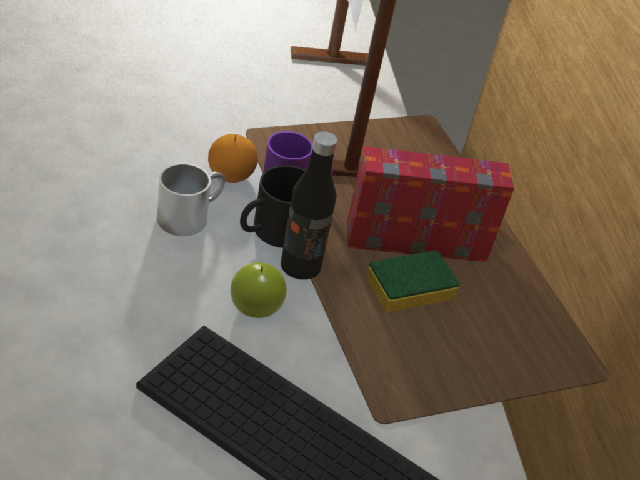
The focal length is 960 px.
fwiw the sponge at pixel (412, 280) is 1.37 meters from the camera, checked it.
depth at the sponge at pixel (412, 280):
1.37 meters
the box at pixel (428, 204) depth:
1.39 meters
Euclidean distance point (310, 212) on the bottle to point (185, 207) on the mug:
0.2 meters
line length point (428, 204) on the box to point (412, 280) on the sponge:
0.12 meters
